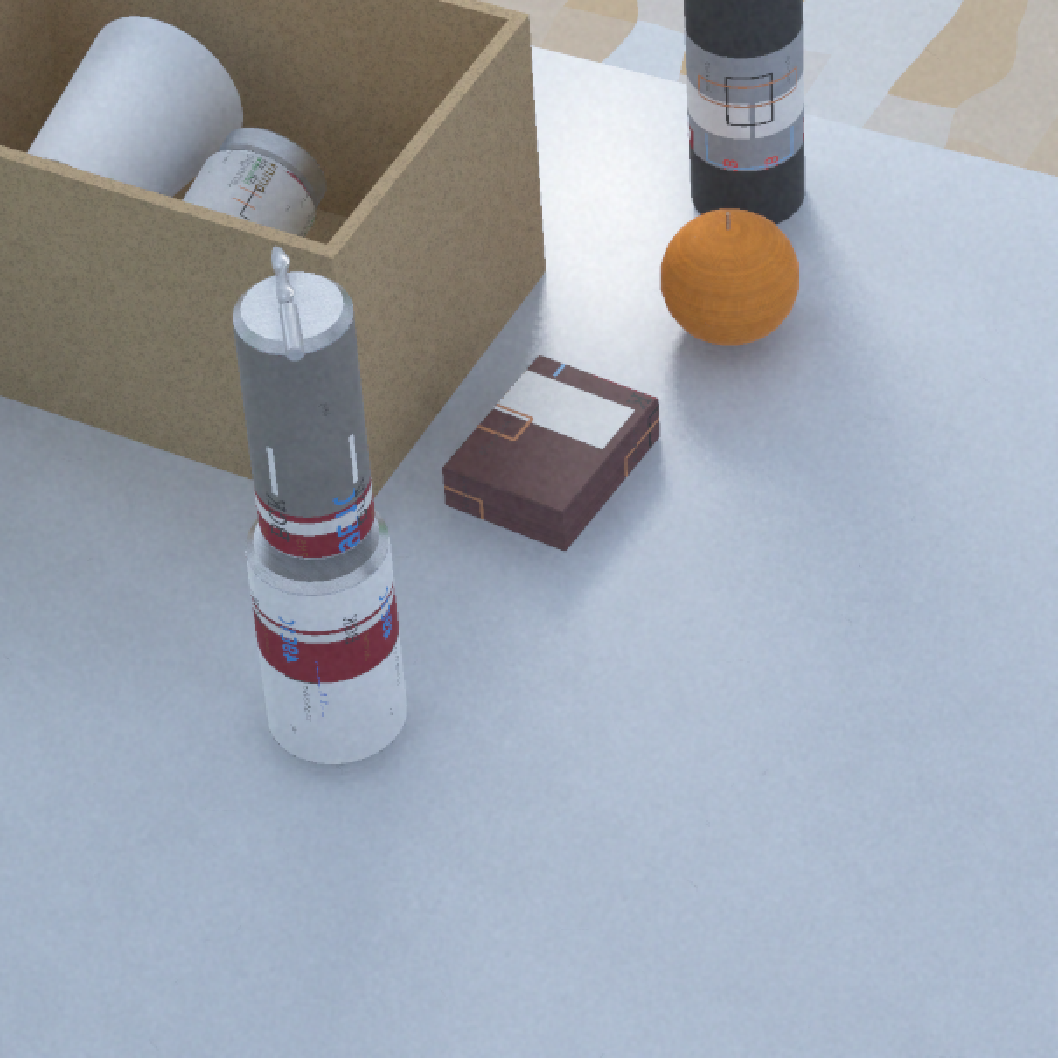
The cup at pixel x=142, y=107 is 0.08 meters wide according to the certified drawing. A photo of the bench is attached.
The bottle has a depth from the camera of 2.26 meters.
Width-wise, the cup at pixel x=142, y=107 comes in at 0.08 meters.
